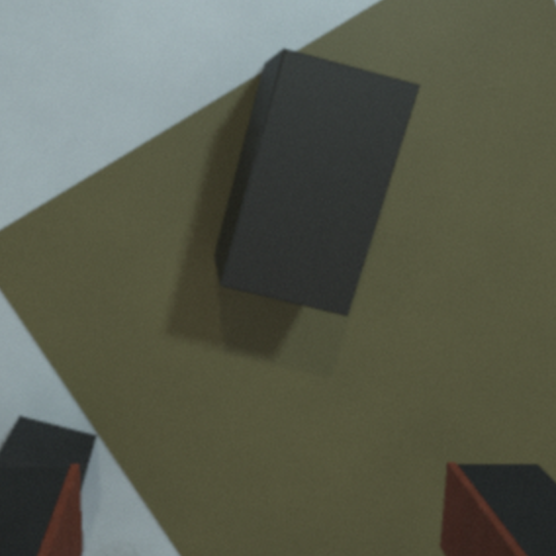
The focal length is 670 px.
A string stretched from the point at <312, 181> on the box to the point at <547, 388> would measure 0.166 metres.
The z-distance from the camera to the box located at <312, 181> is 0.227 metres.
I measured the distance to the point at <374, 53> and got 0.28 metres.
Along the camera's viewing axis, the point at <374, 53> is 0.28 metres out.
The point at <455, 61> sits 0.285 metres from the camera.
